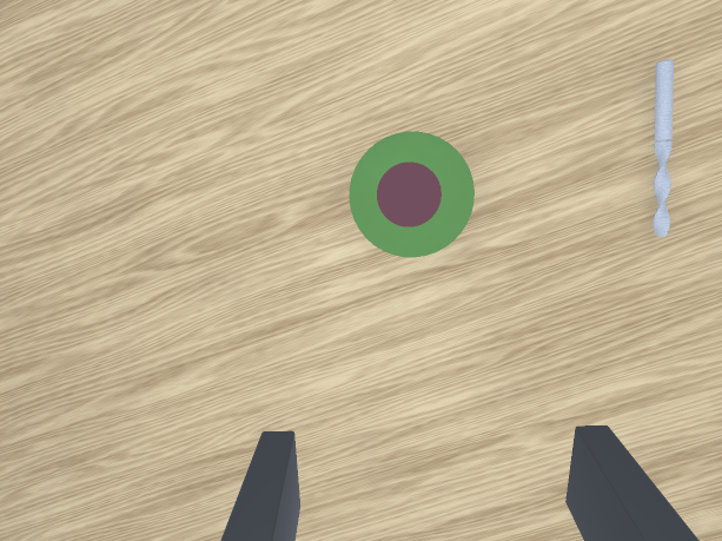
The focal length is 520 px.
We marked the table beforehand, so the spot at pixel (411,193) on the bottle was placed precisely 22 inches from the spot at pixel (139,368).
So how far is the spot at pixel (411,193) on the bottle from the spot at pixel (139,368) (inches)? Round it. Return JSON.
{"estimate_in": 22}
